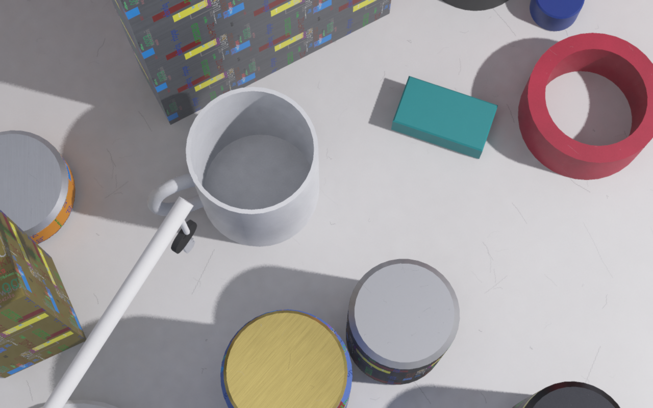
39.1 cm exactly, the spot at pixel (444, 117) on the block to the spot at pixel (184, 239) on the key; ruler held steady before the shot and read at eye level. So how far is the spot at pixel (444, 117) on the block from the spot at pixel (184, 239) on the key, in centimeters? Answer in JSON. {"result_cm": 39.1}
